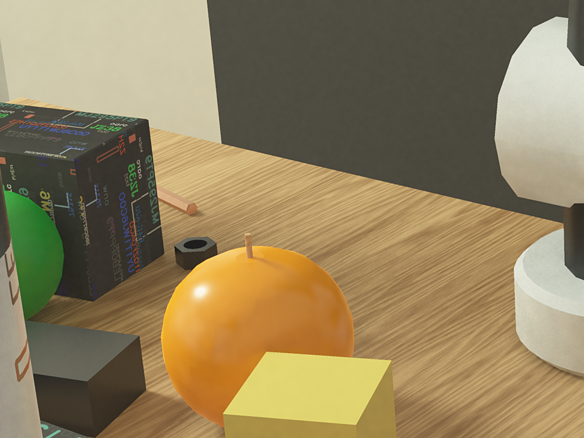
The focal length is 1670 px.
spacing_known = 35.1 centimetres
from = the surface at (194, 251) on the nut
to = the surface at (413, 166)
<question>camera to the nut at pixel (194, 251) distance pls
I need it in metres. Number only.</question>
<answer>0.784</answer>
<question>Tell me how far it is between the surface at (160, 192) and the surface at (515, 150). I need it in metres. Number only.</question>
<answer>0.268</answer>
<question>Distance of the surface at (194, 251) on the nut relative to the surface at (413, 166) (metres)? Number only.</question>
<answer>0.351</answer>
